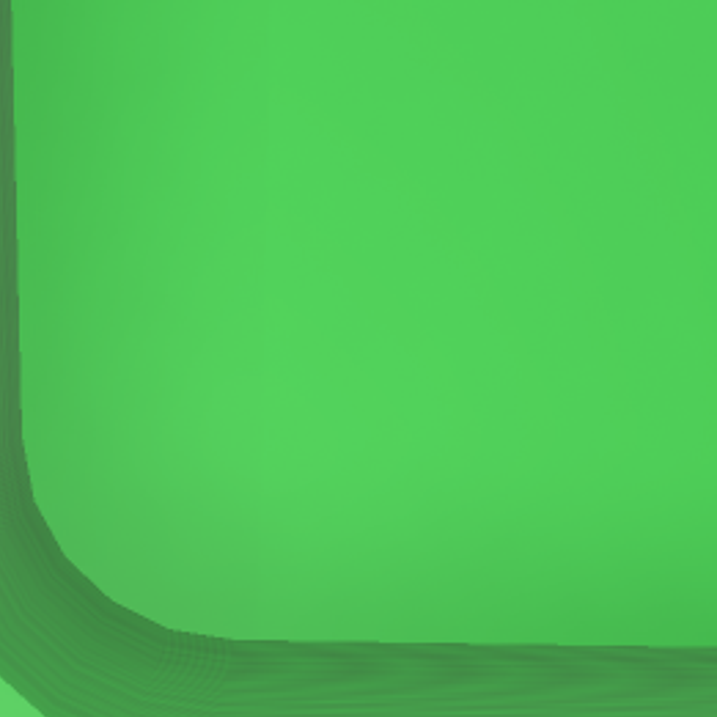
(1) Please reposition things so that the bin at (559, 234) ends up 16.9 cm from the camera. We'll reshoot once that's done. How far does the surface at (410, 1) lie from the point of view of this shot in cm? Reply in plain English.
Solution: The surface at (410, 1) sits 21.5 cm from the camera.
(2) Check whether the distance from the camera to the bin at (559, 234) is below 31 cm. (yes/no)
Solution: Yes
